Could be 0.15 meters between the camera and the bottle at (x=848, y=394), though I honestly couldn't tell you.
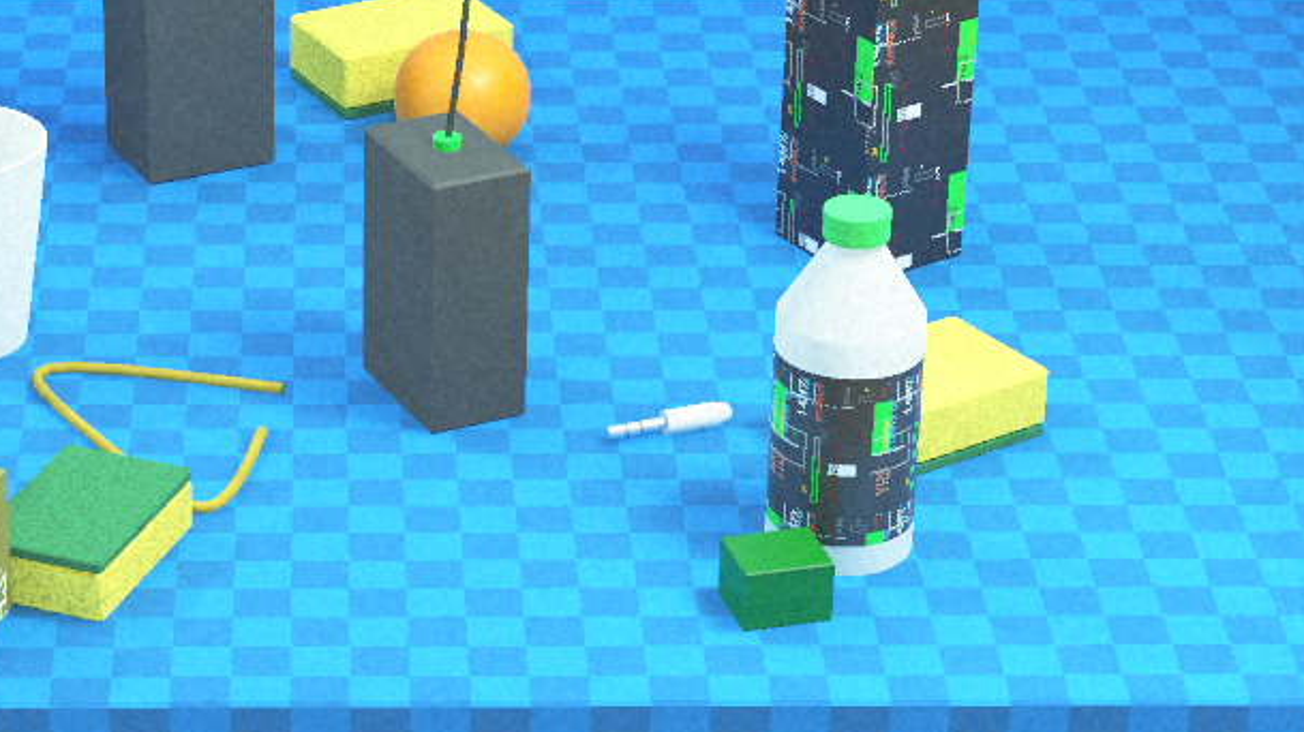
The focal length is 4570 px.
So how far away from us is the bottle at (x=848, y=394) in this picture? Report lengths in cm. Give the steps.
Physical span ≈ 17.5 cm
Opposite edges: (835, 574), (858, 196)
Span in the image = sqrt((858 - 835)^2 + (574 - 196)^2) = 379 px
Distance = focal length * physical span / span in the image = 4570 * 17.5 / 379 = 211.0 cm
